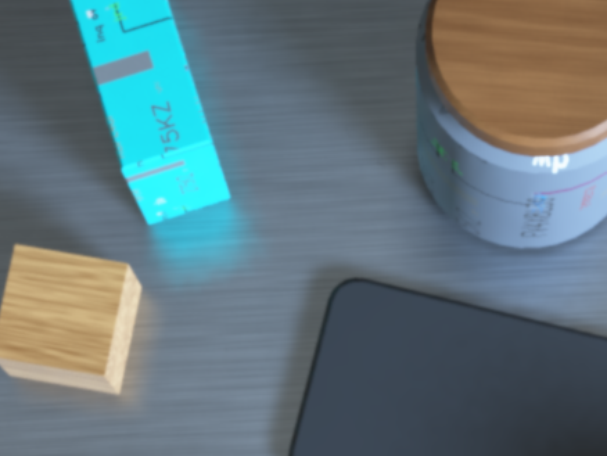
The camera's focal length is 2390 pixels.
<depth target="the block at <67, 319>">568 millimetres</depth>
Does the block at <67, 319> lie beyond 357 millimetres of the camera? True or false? True
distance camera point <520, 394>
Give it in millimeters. 580
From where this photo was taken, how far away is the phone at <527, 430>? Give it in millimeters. 578
